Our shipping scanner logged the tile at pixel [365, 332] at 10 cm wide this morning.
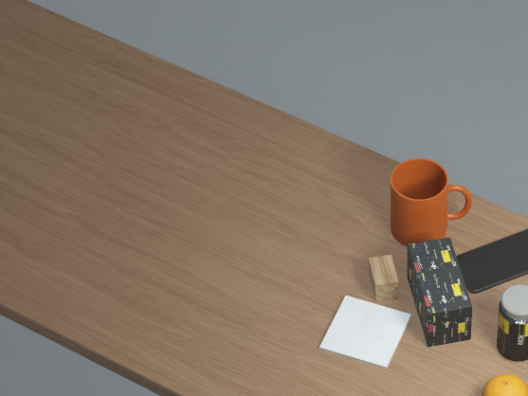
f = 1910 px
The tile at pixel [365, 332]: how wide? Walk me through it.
Actual size = 10.0 cm (given)
Answer: 10.0 cm
